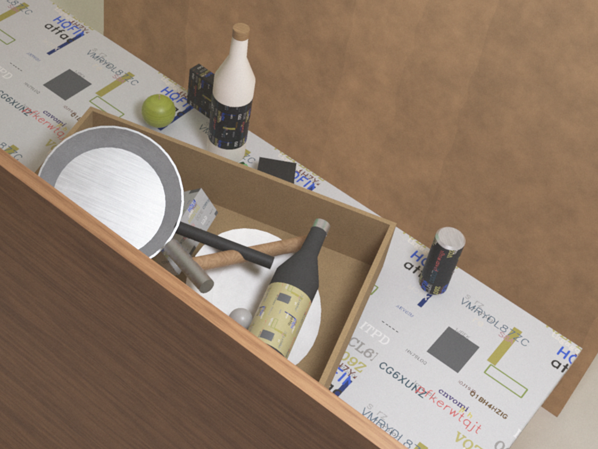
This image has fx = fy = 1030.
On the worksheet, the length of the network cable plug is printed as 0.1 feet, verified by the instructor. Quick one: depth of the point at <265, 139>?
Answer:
Roughly 8.5 feet
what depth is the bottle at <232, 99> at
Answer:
Roughly 6.2 feet
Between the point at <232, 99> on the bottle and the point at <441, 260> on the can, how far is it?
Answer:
Roughly 1.6 feet
